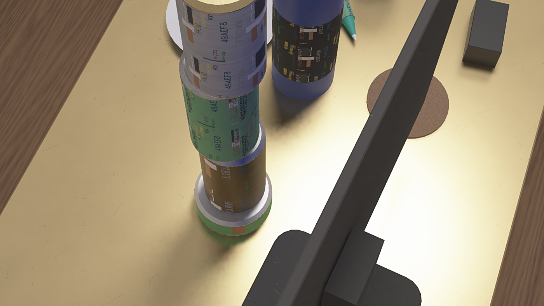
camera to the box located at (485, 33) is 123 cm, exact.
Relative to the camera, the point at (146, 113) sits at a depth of 121 cm.
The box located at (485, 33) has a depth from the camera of 123 cm.
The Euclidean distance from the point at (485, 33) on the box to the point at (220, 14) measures 65 cm.
